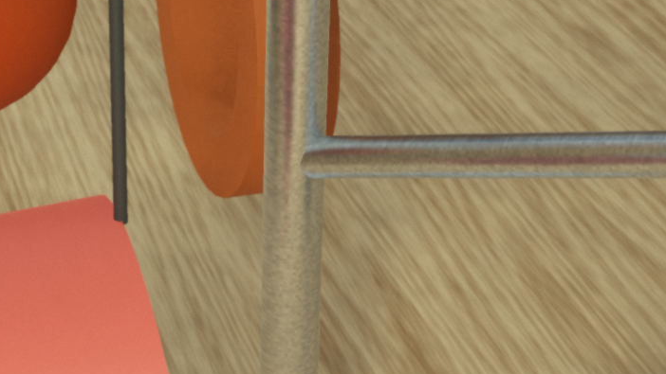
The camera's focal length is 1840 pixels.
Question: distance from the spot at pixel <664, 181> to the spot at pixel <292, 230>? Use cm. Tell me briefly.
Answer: approx 49.8 cm

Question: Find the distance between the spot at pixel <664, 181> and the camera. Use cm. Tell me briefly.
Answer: Maybe 94.3 cm.

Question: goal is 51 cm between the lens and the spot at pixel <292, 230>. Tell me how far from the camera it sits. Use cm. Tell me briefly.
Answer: Estimated at 47.9 cm.

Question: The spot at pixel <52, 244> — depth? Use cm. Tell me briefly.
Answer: Around 35.6 cm.

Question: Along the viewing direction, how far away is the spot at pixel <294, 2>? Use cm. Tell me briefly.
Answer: Depth: 45.1 cm.

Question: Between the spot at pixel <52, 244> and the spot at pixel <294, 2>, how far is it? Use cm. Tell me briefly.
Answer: About 11.9 cm apart.

